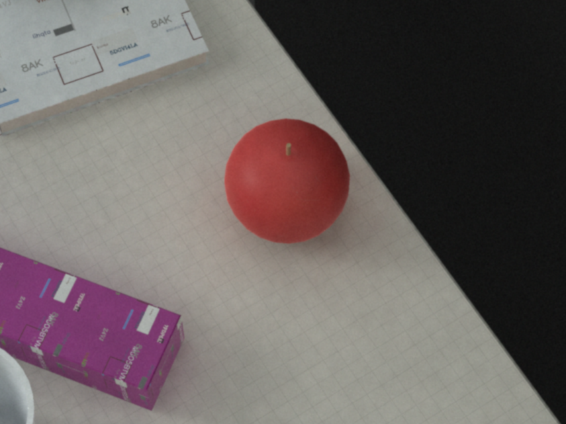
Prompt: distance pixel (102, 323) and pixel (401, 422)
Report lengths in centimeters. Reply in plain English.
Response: Straight line: 17.6 cm.

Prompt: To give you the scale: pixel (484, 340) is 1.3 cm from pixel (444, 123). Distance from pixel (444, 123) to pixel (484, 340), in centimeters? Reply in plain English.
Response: Roughly 55.3 cm. The 1.3 cm figure must have the wrong number or unit.

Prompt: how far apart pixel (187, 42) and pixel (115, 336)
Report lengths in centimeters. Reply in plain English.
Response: About 20.8 cm, straight-line.

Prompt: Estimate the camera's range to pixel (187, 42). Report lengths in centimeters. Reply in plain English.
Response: The camera is 84.1 cm from pixel (187, 42).

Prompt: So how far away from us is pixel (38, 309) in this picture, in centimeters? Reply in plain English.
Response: Around 73.9 cm.

